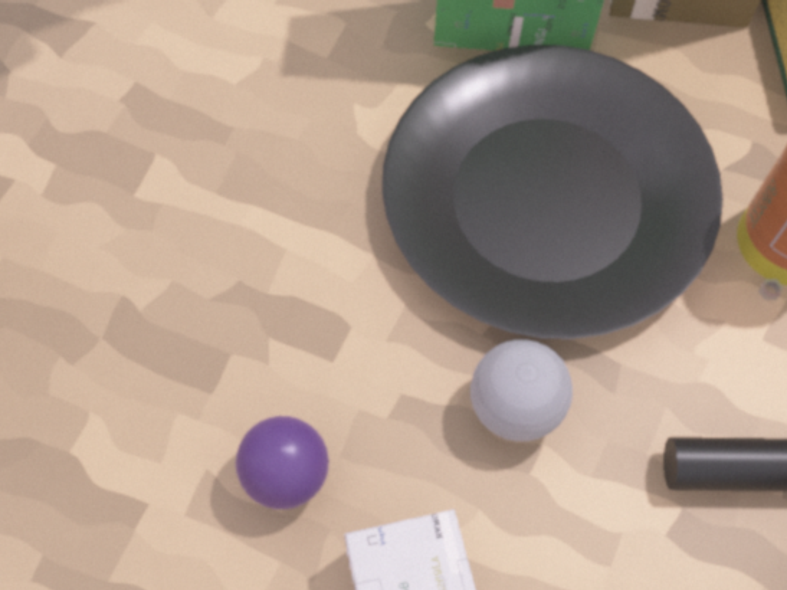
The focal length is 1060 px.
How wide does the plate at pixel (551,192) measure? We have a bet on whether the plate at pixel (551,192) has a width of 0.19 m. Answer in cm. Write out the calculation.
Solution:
Depth: about 54.1 cm
Edge pixels: (381, 191), (721, 191)
Apparent span = 721 - 381 = 340 px
Physical span = depth * apparent span / focal length = 54.1 * 340 / 1060 = 17.4 cm
